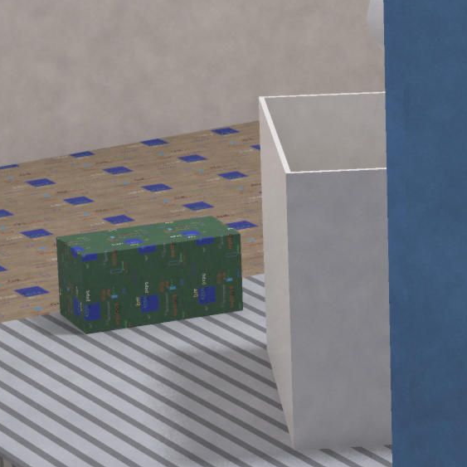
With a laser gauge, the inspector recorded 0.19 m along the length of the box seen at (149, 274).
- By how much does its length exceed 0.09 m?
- 0.1 m
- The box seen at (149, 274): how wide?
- Approximately 0.11 m
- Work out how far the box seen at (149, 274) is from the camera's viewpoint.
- Approximately 3.01 m
